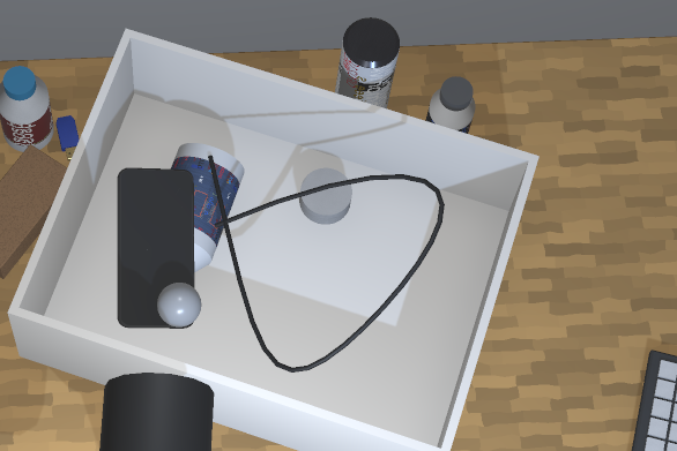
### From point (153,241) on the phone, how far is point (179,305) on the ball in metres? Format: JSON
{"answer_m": 0.08}

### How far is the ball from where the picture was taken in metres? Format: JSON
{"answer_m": 1.64}

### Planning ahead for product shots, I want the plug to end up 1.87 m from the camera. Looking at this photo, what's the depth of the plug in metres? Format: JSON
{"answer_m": 1.82}

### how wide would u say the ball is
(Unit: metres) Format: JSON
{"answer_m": 0.04}

